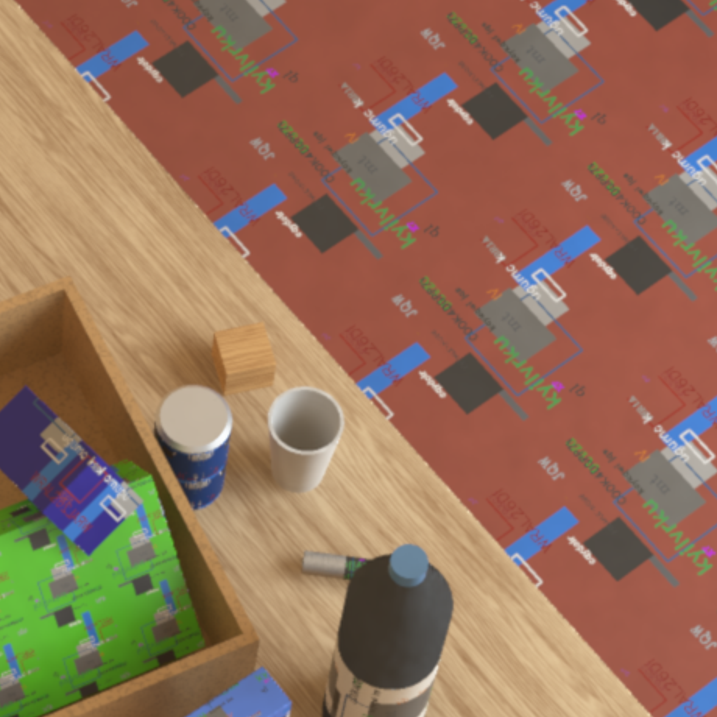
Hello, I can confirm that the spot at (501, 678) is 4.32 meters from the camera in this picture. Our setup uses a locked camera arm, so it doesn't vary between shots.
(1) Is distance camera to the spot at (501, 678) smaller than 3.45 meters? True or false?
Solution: False
